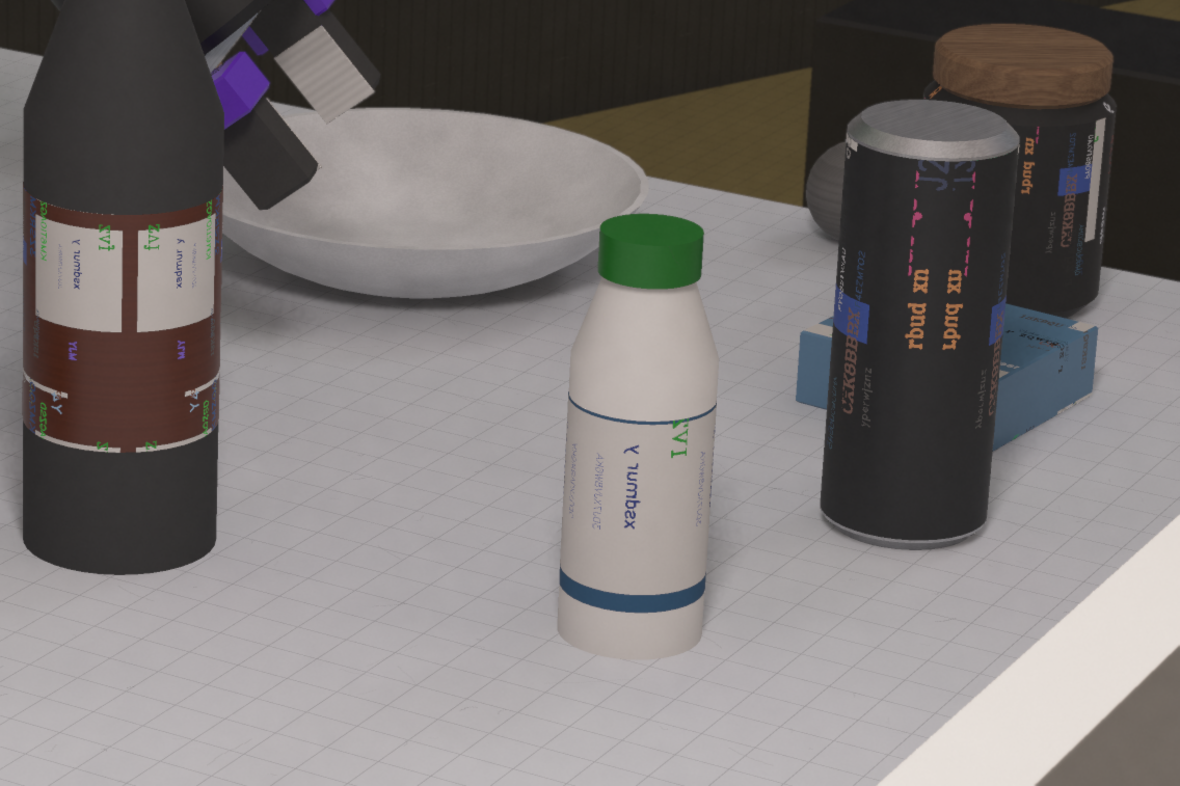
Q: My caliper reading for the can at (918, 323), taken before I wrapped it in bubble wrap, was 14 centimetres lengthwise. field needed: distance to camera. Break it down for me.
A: Real span = 14.0 cm (as stated)
Endpoints: (898, 549), (936, 101)
Apparent span = √((936 − 898)² + (549 − 101)²) = 450 px
Focal length ≈ 4170 px
Distance = focal length × real span / apparent span = 4170 × 14.0 / 450 = 129.7 cm
